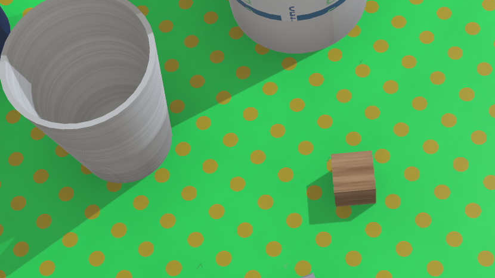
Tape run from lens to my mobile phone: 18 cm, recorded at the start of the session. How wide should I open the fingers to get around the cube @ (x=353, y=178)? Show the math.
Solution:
Depth ~ 55.1 cm
Endpoints: (332, 180), (374, 176)
Size in pixels = sqrt((374 - 332)**2 + (180 - 176)**2) = 42 px
Focal length ~ 990 px
Real size = depth * size in pixels / focal length = 55.1 * 42 / 990 = 2.3 cm
